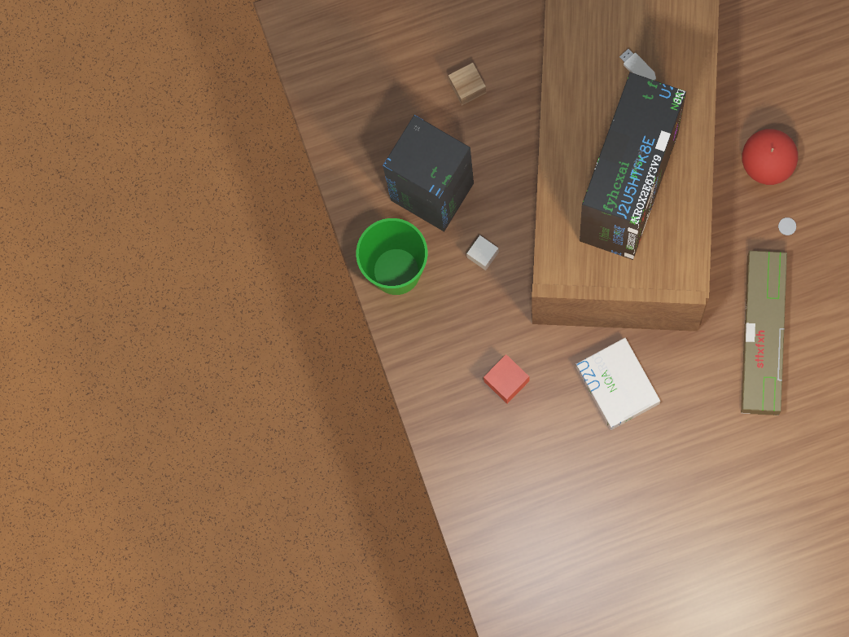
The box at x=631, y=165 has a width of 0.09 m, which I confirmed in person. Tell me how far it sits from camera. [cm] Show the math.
Real span ≈ 9.0 cm, as given
Endpoints: (600, 154), (661, 176)
Span in the image = √((661 - 600)² + (176 - 154)²) = 65 px
Focal length ≈ 3070 px
Distance = focal length × real span / span in the image = 3070 × 9.0 / 65 = 425.1 cm
